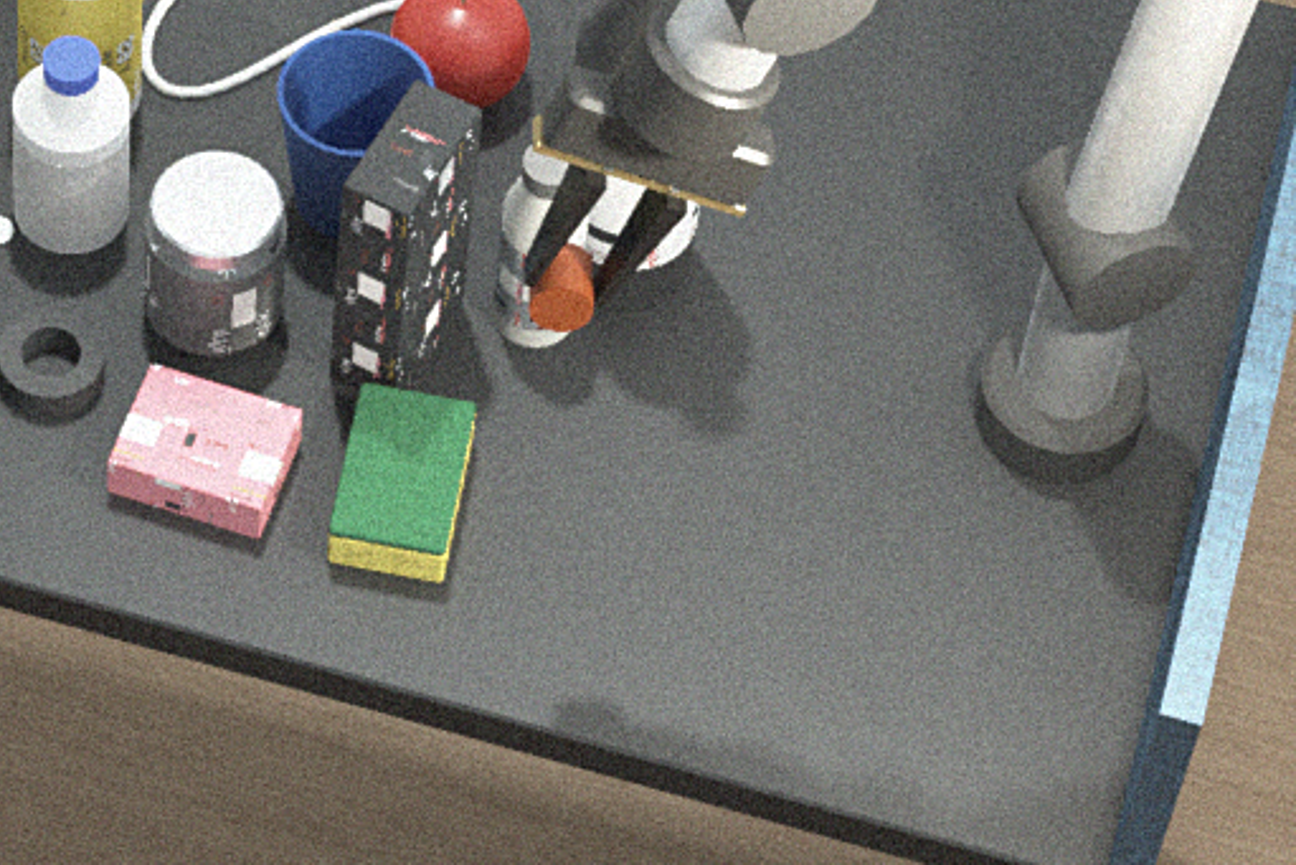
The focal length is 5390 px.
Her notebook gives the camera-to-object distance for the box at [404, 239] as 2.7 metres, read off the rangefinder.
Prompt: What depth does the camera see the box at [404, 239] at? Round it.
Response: It's 2.7 metres away.

